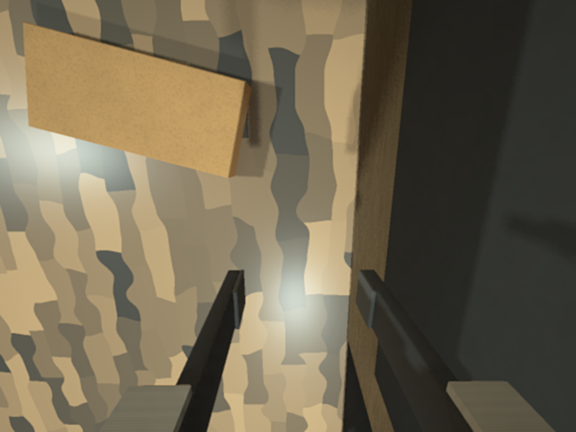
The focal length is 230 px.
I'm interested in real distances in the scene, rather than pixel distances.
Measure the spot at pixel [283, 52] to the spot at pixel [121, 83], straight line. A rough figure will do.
13 cm
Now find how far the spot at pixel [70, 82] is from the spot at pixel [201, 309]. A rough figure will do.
24 cm
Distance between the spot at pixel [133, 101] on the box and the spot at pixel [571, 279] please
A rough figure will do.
56 cm
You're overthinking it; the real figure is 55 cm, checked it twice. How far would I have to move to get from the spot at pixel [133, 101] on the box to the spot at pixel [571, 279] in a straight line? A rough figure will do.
55 cm
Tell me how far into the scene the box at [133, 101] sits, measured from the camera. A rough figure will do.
18 cm
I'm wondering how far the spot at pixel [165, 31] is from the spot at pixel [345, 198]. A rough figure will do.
21 cm
